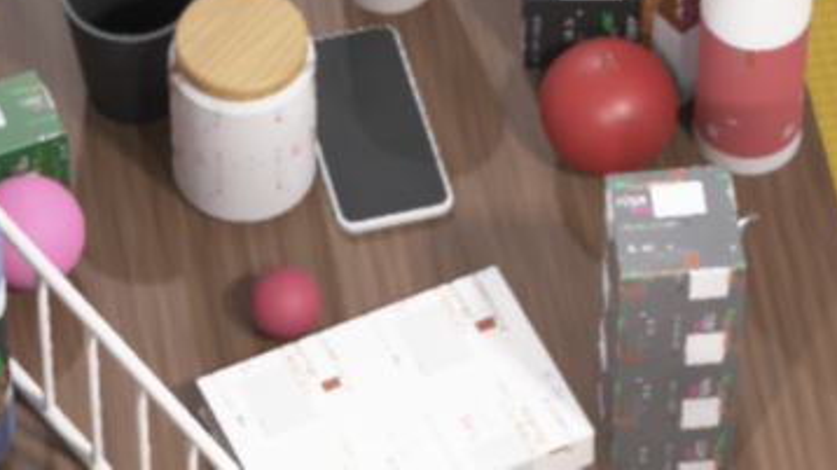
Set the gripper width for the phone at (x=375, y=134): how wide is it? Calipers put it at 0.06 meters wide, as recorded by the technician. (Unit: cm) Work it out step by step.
Actual size ~ 6.0 cm (as stated)
There's nothing to calculate: the width is 6.0 cm.
